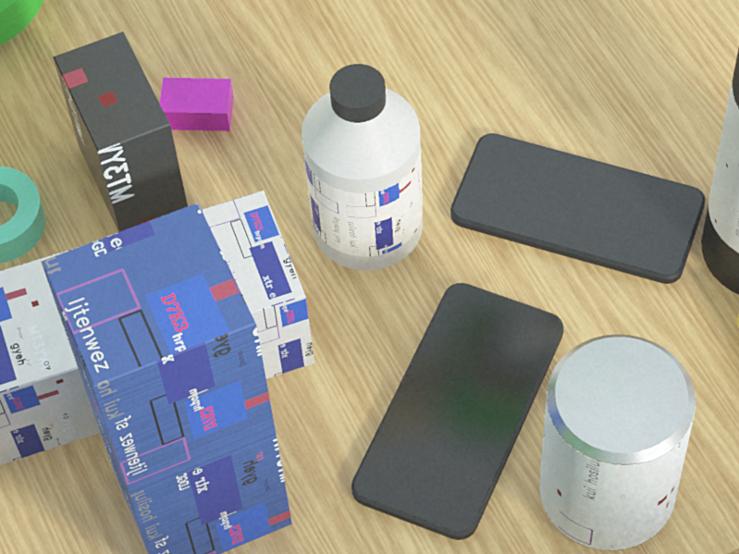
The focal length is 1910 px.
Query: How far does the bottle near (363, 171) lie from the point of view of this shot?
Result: 104cm
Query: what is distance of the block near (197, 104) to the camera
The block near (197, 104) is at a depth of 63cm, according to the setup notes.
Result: 63cm
